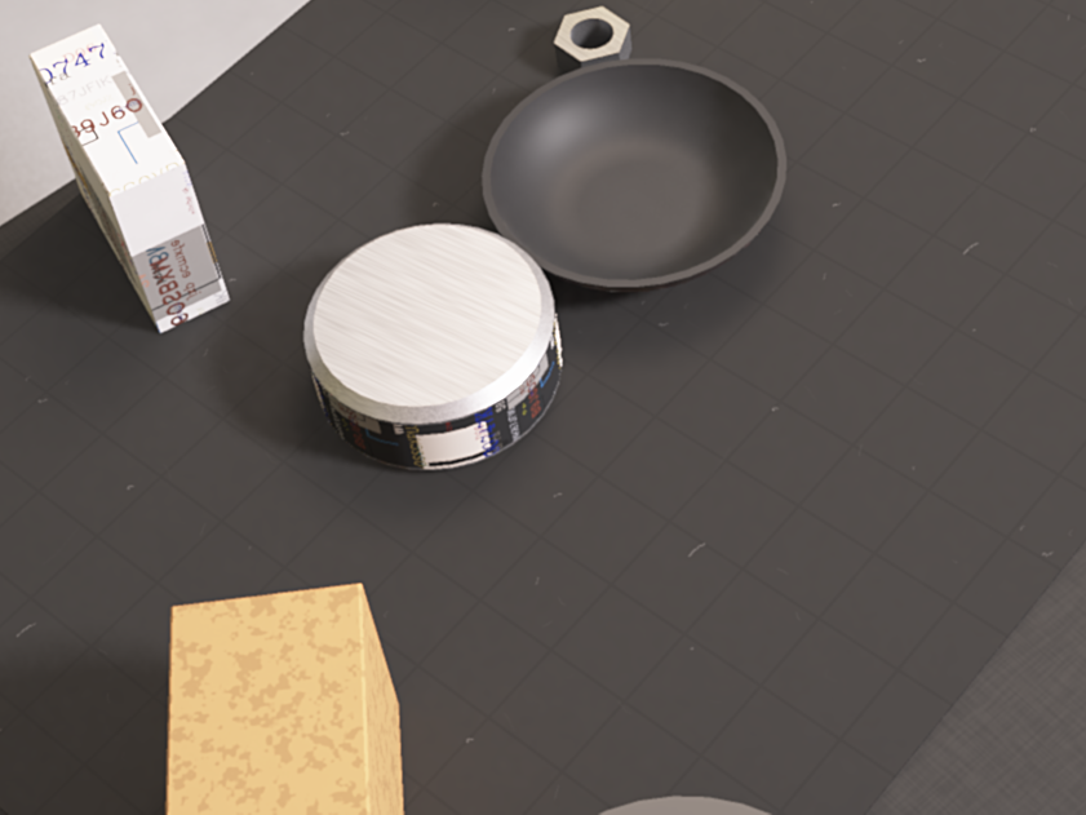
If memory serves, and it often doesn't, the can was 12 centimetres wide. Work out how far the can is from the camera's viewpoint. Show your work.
True size ≈ 8.3 cm
Opposite edges: (313, 377), (555, 316)
Size in the image = √((555 - 313)² + (377 - 316)²) = 250 px
Focal length ≈ 2320 px
Depth = focal length · true size / size in the image = 2320 · 8.3 / 250 = 77.0 cm
